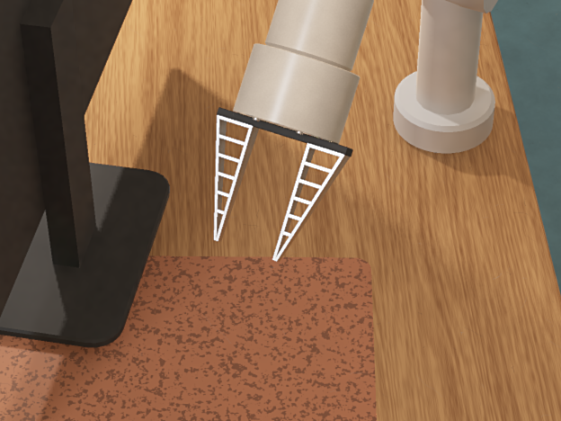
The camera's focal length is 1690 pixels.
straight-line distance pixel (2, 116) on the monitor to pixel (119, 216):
0.26 m.
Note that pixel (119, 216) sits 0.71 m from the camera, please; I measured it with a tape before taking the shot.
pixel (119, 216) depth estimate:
0.71 m.
